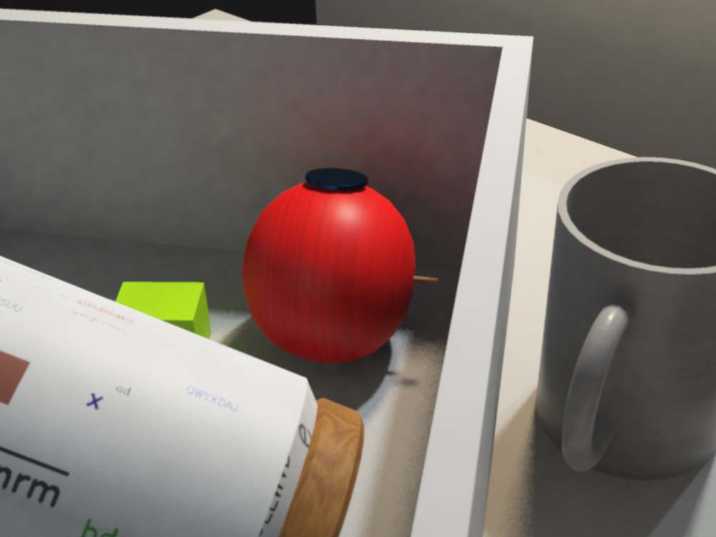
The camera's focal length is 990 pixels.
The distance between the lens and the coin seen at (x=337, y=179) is 401 millimeters.
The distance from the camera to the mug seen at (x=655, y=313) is 326 millimeters.
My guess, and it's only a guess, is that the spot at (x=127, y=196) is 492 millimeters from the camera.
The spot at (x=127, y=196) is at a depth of 490 millimeters.
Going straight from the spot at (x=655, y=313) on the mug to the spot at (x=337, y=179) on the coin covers 140 millimeters.
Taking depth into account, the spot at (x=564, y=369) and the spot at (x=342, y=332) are 86 millimeters apart.
